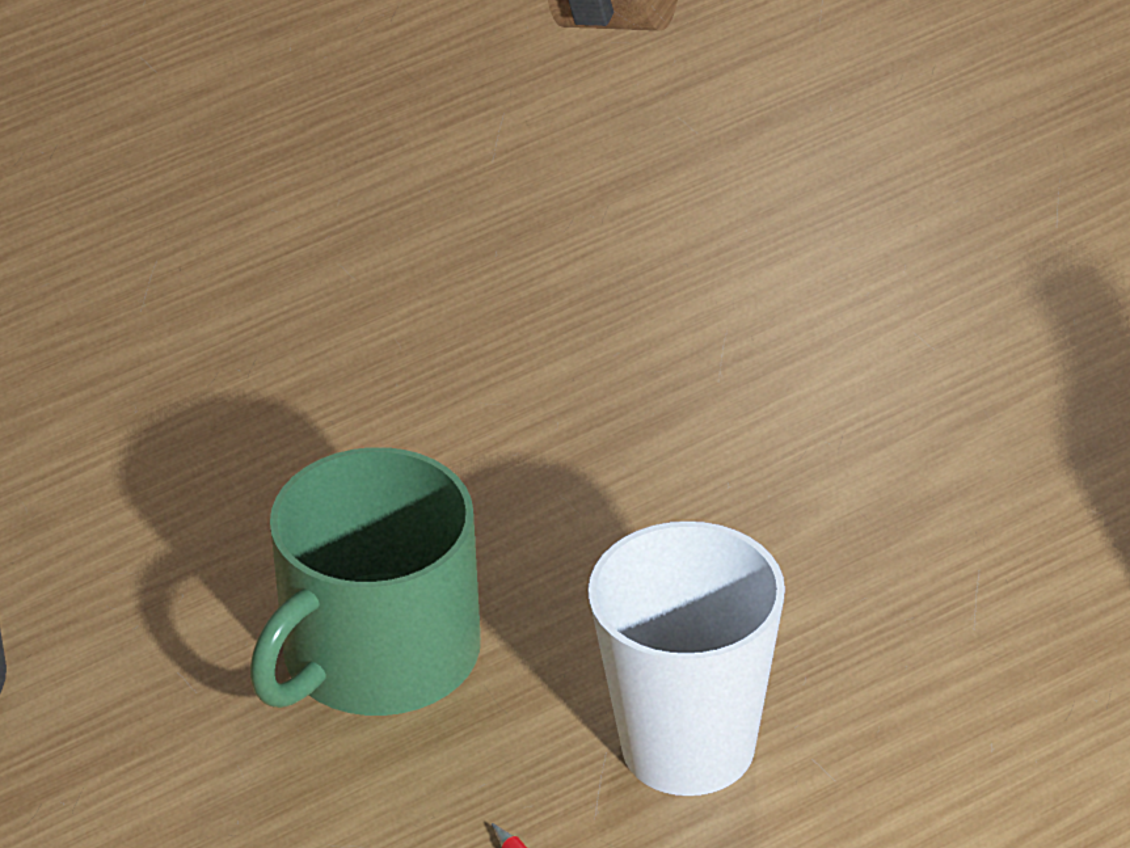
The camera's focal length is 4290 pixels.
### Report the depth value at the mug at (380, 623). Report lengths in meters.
1.75

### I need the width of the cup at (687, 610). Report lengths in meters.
0.07

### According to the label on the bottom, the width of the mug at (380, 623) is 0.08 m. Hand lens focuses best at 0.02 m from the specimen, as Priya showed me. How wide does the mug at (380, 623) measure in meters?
0.08

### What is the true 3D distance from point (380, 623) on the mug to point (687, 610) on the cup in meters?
0.12

